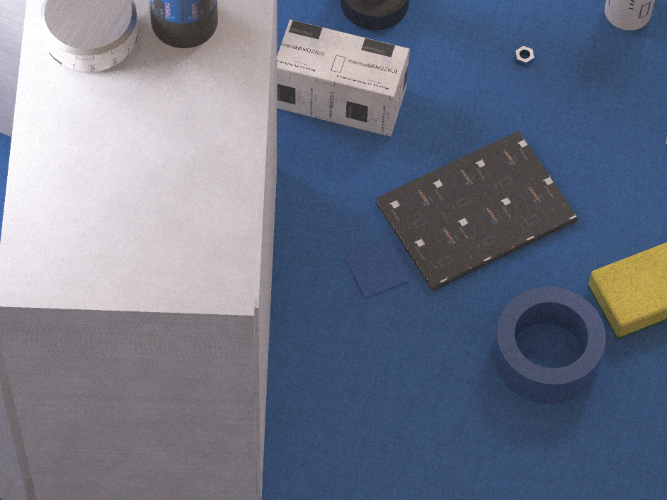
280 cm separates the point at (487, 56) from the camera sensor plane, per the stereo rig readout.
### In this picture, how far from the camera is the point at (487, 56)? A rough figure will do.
The stated value is 280 cm.

